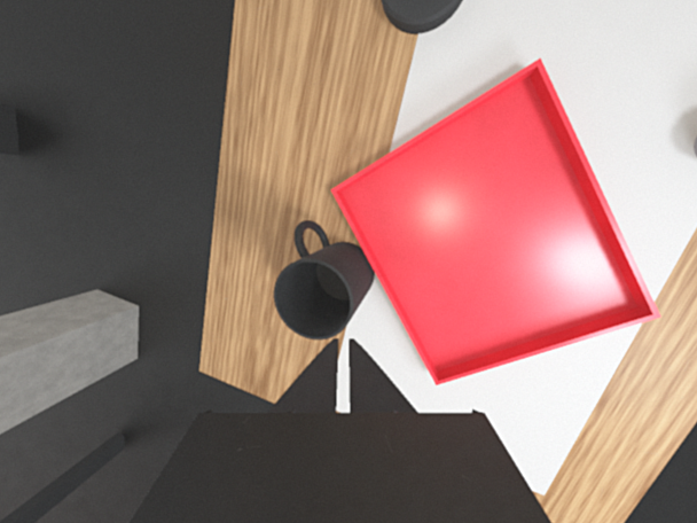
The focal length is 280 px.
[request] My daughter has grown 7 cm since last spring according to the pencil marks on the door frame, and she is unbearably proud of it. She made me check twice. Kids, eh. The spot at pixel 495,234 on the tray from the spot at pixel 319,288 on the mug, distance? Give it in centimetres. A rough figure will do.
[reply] Around 23 cm.
